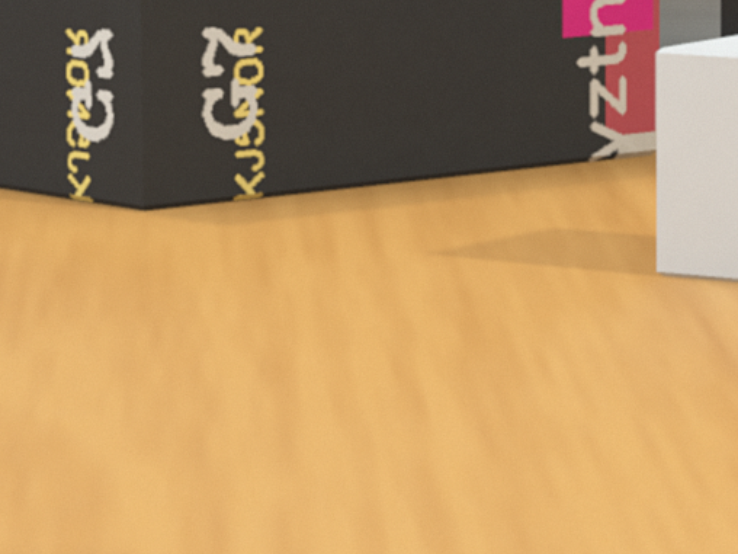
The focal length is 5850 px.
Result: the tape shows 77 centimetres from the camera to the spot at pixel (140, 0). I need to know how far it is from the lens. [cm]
77

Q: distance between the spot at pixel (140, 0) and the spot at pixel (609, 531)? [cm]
23.9

